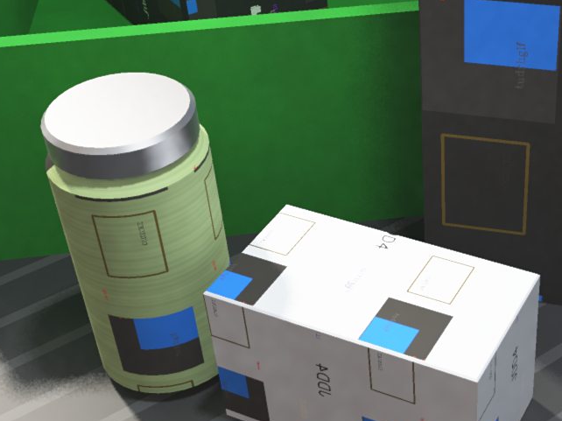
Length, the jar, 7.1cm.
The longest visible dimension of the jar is 7.1cm.
